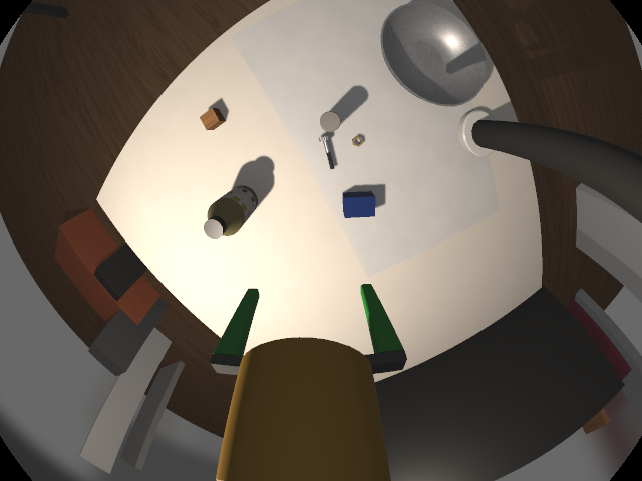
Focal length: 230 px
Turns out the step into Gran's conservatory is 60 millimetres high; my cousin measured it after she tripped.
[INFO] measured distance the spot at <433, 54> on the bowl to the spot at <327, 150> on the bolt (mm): 269
